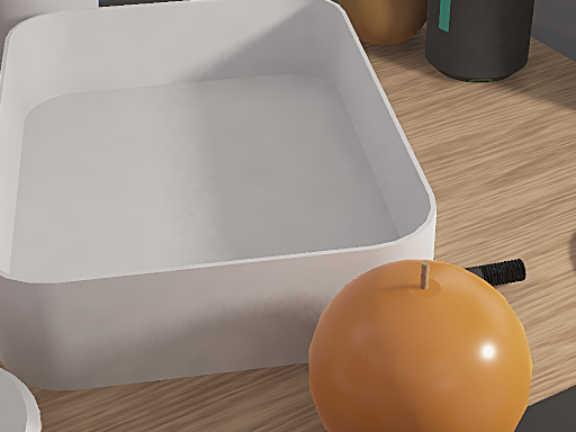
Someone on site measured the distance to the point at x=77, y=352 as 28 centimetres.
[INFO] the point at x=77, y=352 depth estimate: 28 centimetres
